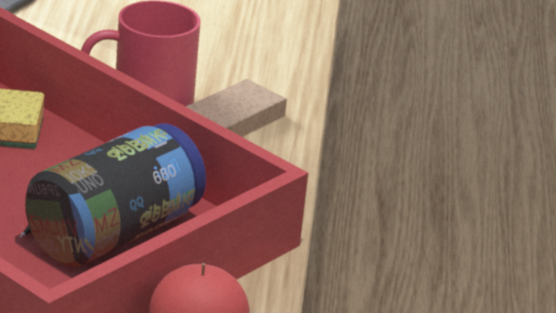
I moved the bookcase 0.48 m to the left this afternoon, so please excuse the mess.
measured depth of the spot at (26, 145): 1.81 m.
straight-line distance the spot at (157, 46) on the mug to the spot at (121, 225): 0.26 m.
